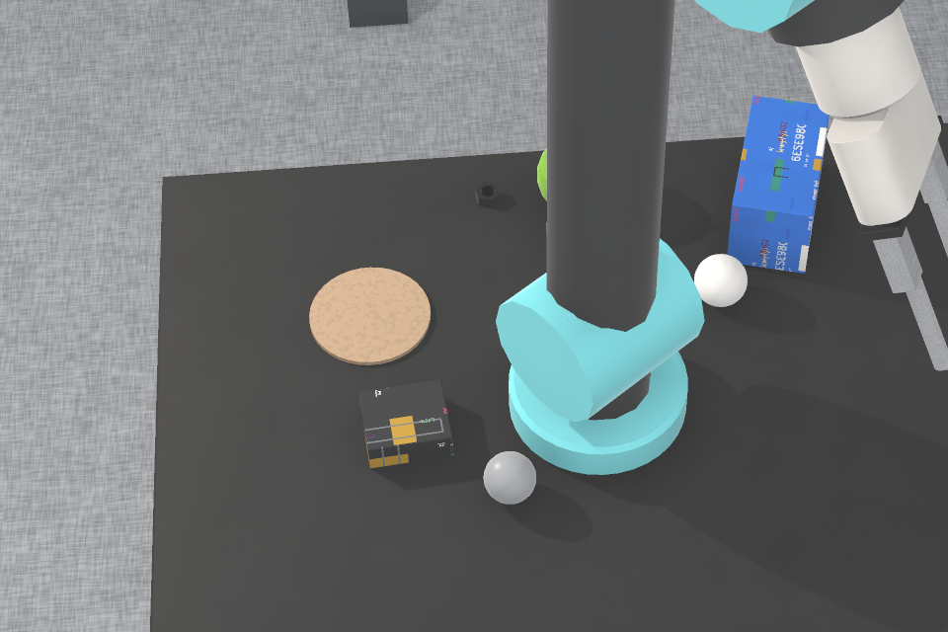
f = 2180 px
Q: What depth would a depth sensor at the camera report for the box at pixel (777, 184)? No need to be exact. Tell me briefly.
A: Close to 1.7 meters.
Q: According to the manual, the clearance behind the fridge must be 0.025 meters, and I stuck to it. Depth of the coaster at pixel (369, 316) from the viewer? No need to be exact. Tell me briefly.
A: I'd say 1.8 meters.
